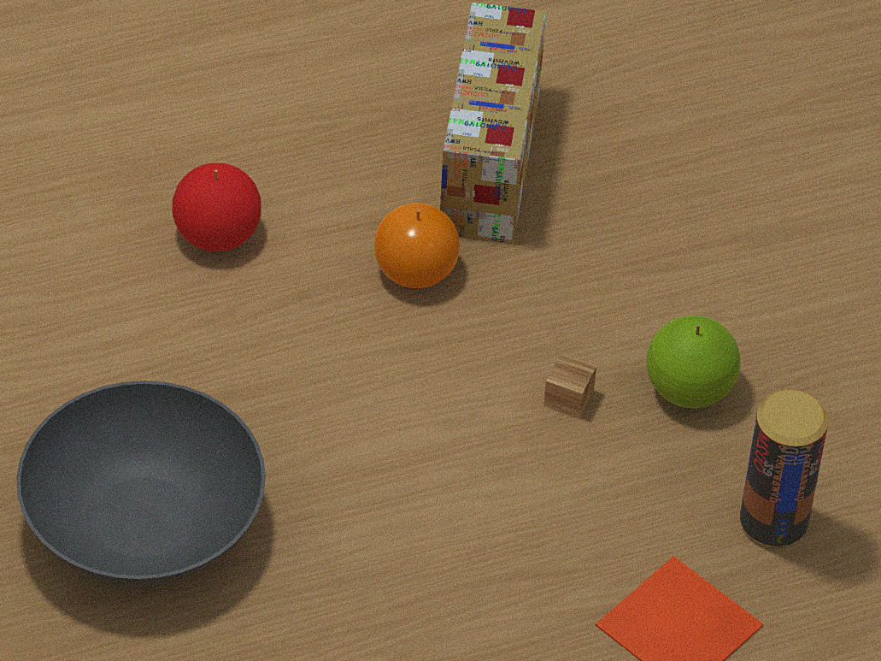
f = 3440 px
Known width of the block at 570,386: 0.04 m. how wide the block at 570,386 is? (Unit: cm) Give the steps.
Real span: about 4.0 cm (your figure)
Answer: 4.0 cm
